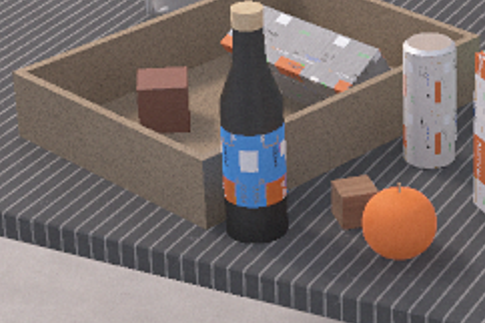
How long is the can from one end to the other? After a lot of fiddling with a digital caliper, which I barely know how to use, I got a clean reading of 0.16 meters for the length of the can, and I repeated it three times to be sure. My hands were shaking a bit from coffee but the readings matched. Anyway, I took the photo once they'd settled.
0.16 meters
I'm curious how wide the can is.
0.06 meters
